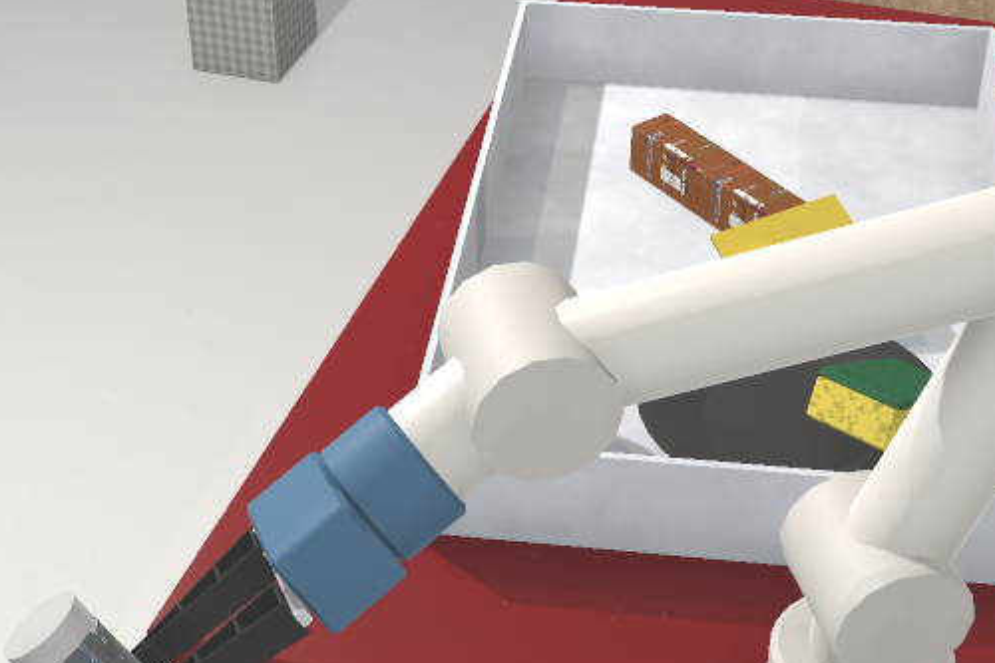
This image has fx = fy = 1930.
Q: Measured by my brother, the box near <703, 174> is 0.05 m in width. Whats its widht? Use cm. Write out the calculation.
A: True span = 5.0 cm (as stated)
So the width is 5.0 cm.
